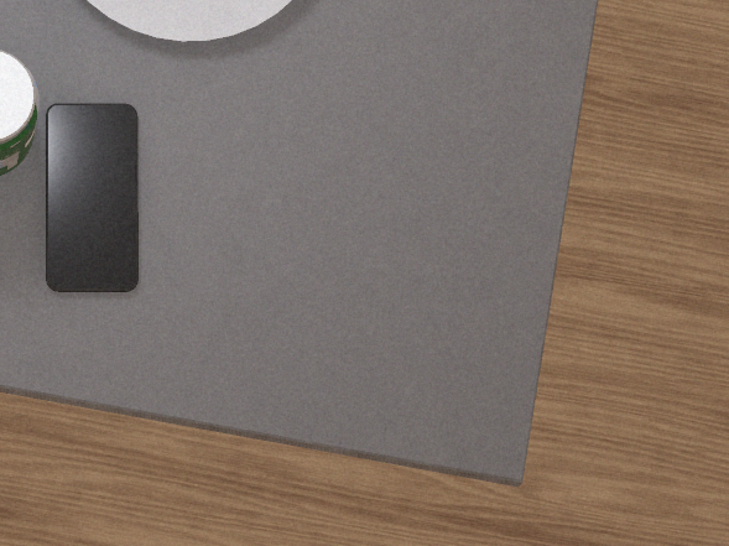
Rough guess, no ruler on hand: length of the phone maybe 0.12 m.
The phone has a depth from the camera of 3.88 m.
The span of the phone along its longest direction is 0.16 m.
